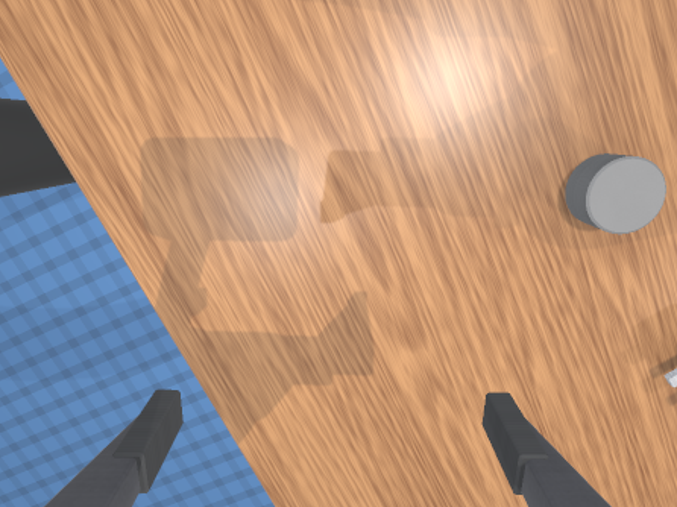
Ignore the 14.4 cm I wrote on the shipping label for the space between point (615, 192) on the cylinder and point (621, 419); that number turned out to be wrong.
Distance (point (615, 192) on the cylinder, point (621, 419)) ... 14.5 cm
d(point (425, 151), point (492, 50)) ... 5.5 cm
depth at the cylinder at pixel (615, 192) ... 19.9 cm
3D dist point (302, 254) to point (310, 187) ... 3.6 cm
